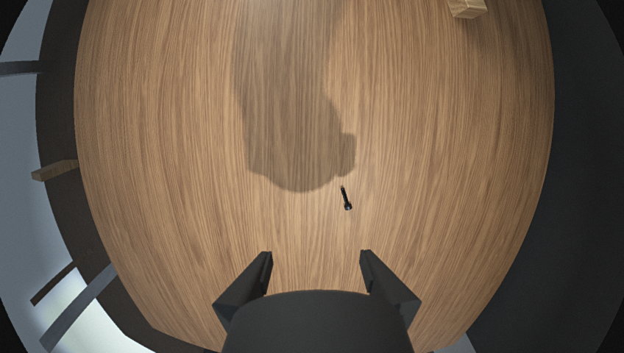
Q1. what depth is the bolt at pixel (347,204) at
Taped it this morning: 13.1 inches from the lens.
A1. 13.1 inches

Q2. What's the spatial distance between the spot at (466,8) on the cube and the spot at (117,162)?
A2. ~29.8 inches

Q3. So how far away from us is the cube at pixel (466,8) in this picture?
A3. ~7.5 inches

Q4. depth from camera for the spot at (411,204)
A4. ~13.4 inches

